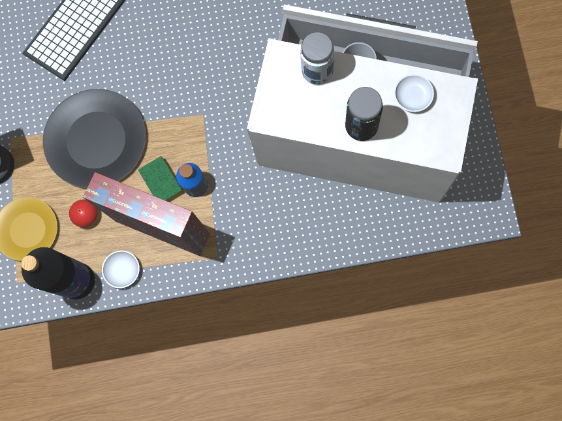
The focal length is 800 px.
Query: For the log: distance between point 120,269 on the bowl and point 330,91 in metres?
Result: 0.66 m
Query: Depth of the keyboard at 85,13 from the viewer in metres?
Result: 2.01 m
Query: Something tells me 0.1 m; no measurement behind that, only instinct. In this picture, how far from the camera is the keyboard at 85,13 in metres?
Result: 2.01 m
